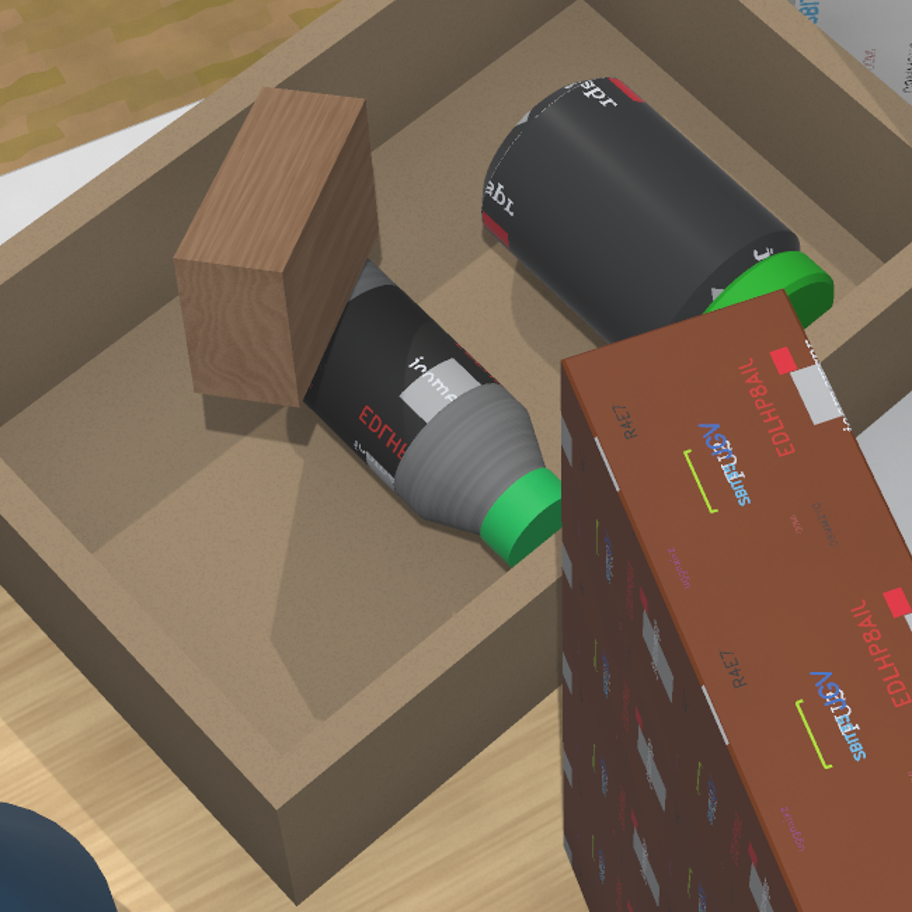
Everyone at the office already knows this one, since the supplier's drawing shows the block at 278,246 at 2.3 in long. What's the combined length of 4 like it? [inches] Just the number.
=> 9.2
